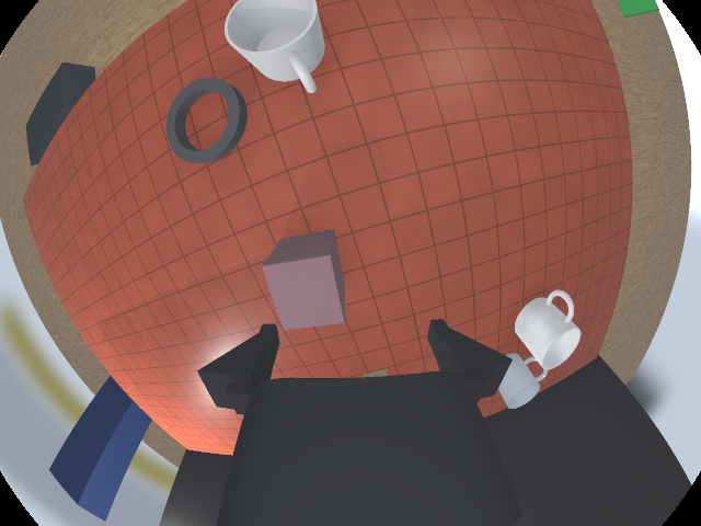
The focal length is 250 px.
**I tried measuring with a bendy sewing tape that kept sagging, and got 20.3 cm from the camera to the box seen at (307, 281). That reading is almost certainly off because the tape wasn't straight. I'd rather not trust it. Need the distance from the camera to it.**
23.5 cm

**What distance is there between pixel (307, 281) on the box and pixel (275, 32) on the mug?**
29 cm

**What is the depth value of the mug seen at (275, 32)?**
19.8 cm

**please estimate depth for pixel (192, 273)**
32.3 cm

